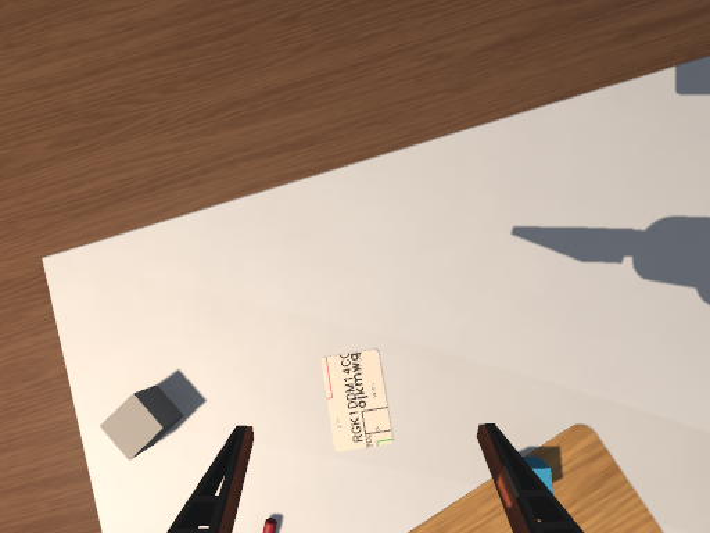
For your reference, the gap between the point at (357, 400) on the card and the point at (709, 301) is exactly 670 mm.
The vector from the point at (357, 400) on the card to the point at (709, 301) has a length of 670 mm.
